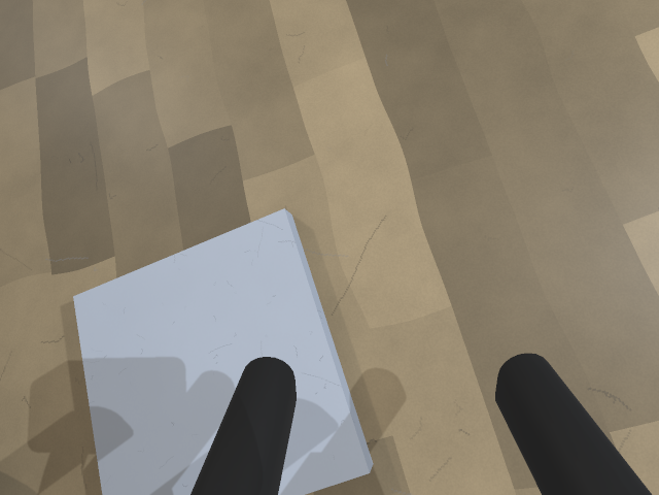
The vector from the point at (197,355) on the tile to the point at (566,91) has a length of 195 mm.
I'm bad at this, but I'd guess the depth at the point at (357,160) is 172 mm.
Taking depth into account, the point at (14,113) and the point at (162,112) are 100 mm apart.
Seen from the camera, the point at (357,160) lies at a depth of 171 mm.
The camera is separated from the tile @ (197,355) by 161 mm.
